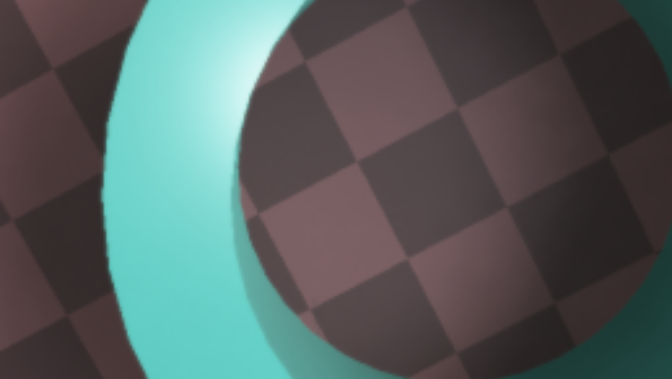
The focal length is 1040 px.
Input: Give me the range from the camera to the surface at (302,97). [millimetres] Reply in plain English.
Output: The depth of the surface at (302,97) is 178 mm.
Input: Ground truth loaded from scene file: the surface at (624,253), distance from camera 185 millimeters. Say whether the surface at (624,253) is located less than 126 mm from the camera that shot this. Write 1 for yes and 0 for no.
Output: 0
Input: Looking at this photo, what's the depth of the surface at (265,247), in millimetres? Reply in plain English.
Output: The surface at (265,247) is at a depth of 180 mm.
